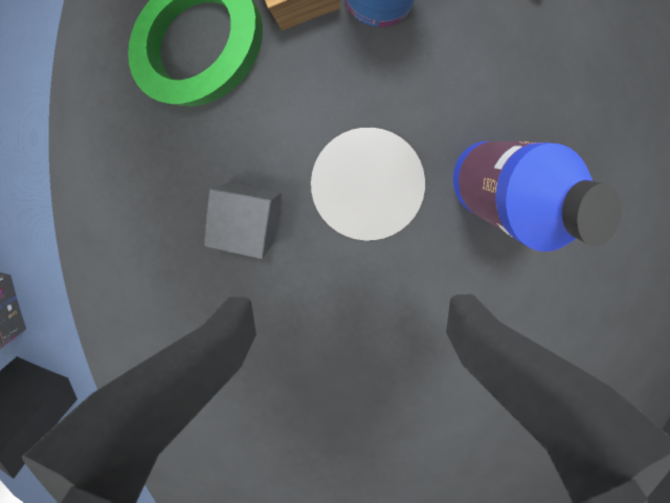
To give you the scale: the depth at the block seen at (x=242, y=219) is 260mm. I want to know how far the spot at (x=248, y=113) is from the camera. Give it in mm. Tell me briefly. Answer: 276mm from the camera.
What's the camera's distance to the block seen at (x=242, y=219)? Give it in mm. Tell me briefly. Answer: From what you told me, 260mm.
